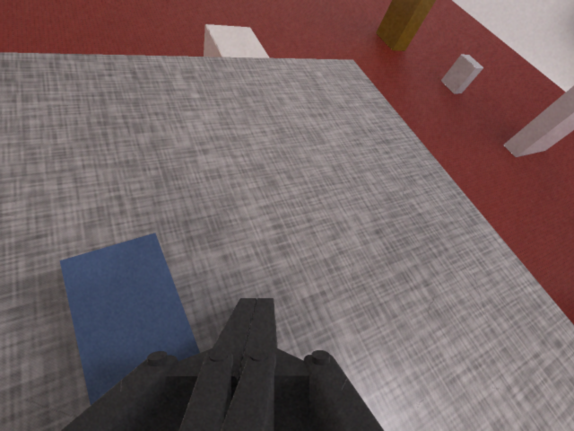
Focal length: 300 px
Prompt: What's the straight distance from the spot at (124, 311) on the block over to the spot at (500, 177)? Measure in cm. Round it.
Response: Roughly 245 cm in a straight line.

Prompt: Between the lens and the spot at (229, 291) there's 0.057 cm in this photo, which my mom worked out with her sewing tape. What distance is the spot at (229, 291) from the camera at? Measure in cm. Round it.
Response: That 0.057 cm doesn't fit this picture. I'd estimate 14 cm.

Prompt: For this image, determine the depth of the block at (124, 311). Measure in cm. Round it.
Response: Its depth is about 10 cm.

